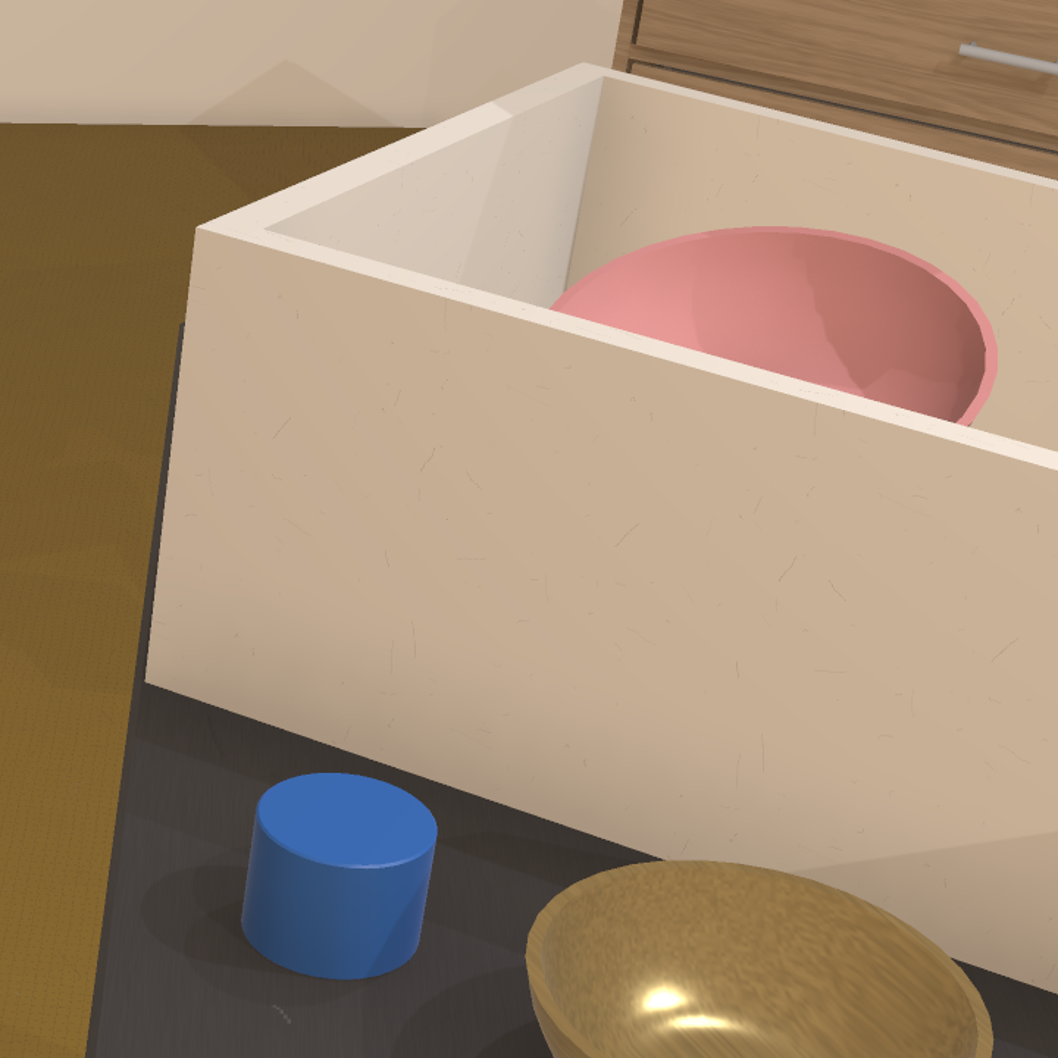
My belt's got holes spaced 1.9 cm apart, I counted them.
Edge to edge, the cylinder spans 3.8 cm.
